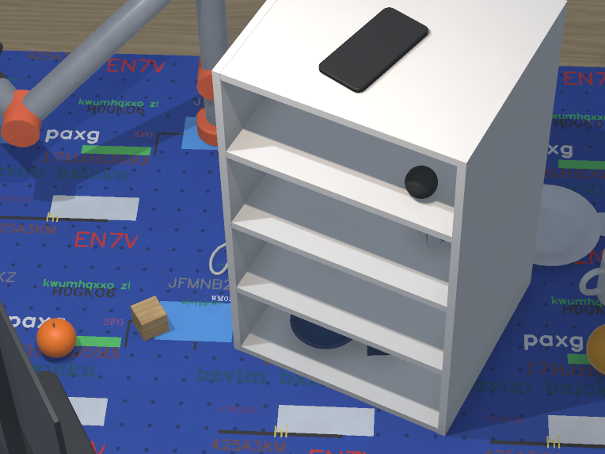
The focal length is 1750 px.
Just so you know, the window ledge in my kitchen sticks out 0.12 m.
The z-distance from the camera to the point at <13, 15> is 4.2 m.
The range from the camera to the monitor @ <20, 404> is 2.4 m.
